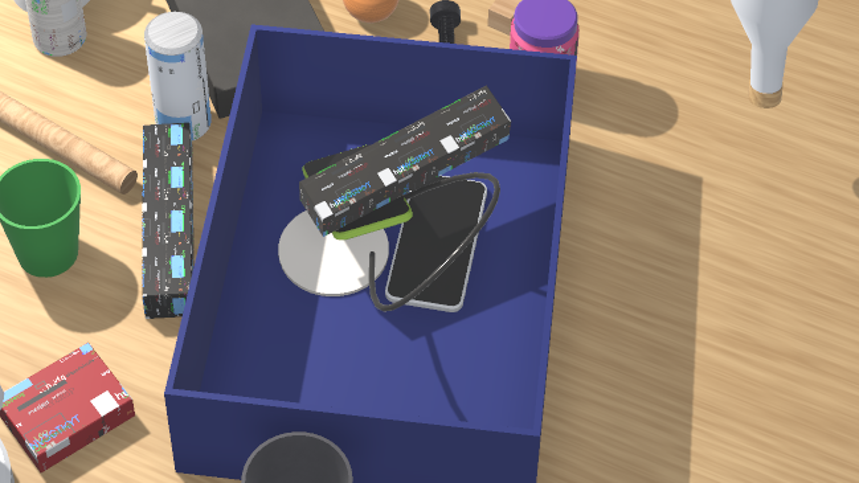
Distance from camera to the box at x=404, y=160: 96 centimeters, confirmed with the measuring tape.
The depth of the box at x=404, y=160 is 96 centimeters.
